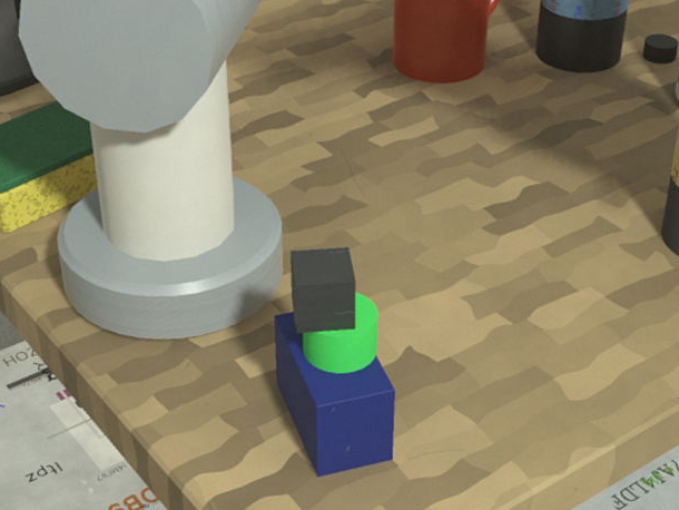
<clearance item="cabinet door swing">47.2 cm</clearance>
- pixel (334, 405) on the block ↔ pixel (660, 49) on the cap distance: 46 cm
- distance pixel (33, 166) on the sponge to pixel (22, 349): 101.1 cm
